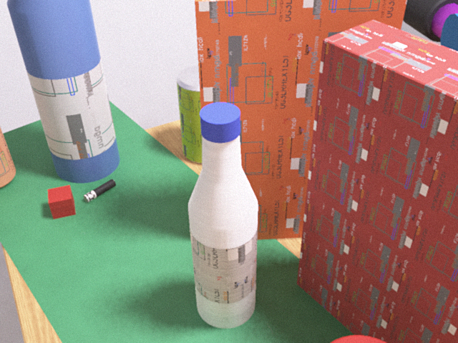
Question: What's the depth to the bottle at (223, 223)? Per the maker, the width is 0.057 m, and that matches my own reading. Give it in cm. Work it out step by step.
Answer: Physical size = 5.7 cm, as given
Endpoints: (189, 215), (257, 215)
Size in the image = 257 - 189 = 68 px
Focal length ≈ 510 px
Depth = focal length × physical size / size in the image = 510 × 5.7 / 68 = 42.8 cm
